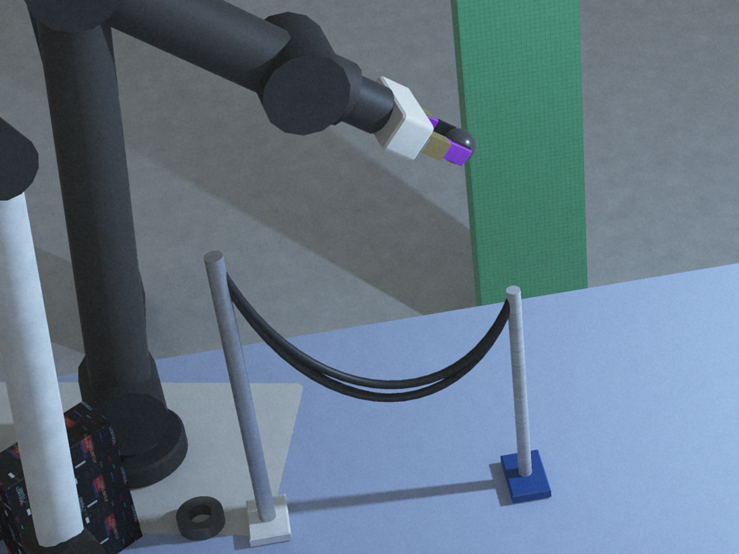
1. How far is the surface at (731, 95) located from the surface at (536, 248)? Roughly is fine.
4 ft
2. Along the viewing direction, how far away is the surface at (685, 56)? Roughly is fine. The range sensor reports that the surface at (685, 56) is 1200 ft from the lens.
It looks closer to 15 ft, so I'd double-check that 1200 ft.
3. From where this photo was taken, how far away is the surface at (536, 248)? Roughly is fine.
11 ft
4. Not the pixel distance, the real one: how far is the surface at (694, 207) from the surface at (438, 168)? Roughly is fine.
2 ft
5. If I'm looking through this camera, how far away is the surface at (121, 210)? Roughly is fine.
6 ft
